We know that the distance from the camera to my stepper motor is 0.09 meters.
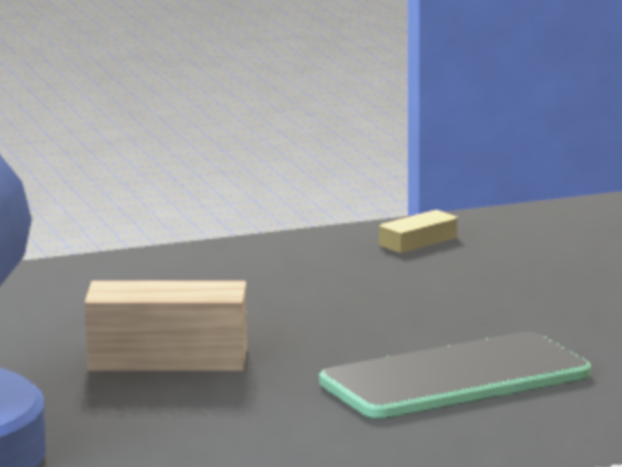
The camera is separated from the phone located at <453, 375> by 1.59 meters.
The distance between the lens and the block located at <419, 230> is 1.84 meters.
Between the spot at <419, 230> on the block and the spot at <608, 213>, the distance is 0.15 meters.
